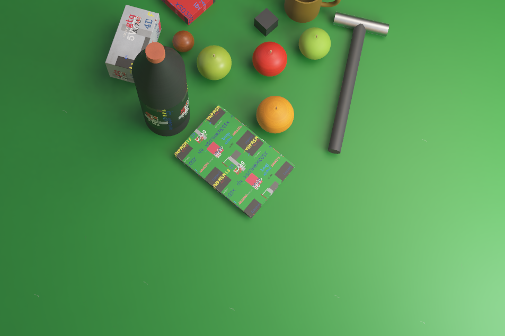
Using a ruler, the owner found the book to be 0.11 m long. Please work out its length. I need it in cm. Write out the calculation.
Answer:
Physical span = 11.0 cm (from the question)
There's nothing to calculate: the length is 11.0 cm.
